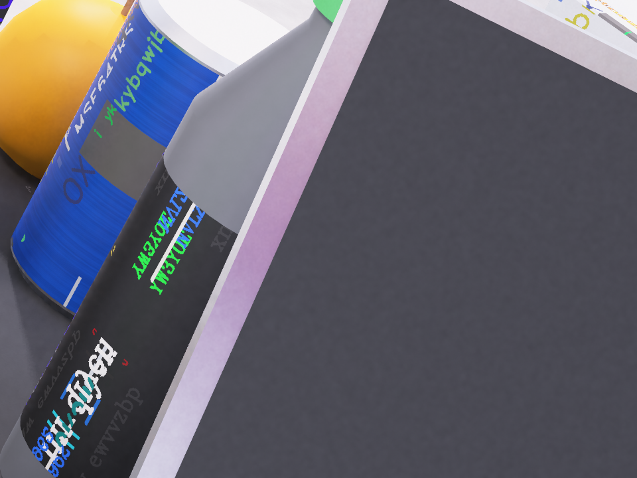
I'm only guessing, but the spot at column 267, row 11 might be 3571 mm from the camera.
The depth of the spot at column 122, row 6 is 921 mm.
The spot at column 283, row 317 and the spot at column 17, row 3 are 3094 mm apart.
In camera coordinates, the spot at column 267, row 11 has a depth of 4254 mm.
